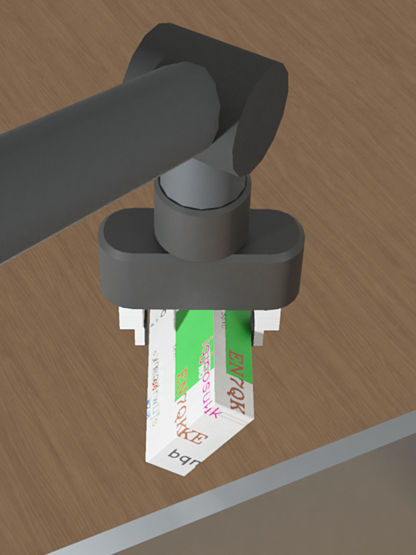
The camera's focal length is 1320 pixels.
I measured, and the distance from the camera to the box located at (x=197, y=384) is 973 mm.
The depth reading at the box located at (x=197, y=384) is 973 mm.
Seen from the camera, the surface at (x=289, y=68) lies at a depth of 3525 mm.
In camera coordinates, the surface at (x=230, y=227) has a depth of 893 mm.
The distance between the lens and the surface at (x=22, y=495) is 2415 mm.
